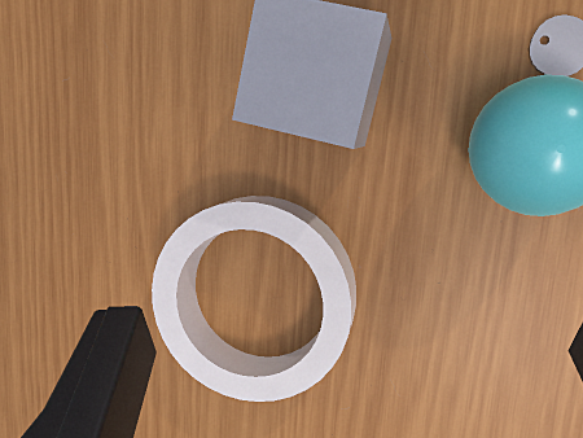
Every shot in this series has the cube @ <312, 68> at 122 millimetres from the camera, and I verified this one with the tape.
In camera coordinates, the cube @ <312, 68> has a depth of 122 millimetres.
